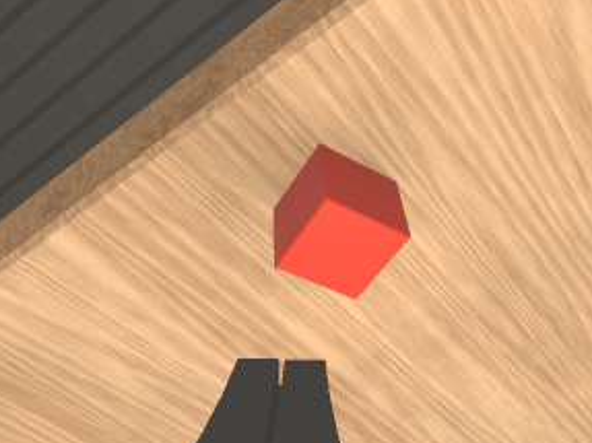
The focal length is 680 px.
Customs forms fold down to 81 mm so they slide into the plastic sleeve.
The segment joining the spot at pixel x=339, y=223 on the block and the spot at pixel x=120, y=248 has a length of 62 mm.
